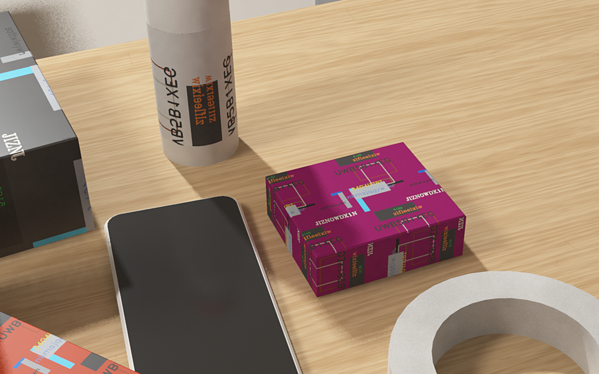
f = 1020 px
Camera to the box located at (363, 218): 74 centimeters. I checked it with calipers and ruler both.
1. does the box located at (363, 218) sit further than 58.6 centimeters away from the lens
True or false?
True
